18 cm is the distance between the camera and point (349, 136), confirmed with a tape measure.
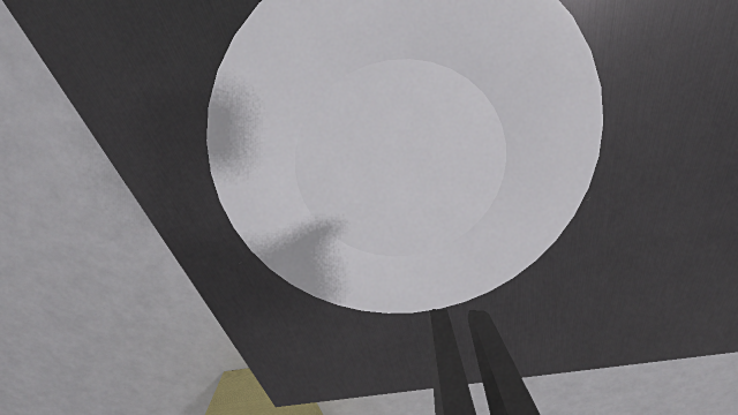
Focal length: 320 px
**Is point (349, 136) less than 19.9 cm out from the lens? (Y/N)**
Y

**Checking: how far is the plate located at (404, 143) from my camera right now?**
Depth: 18.2 cm.

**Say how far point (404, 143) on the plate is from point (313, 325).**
17.1 cm

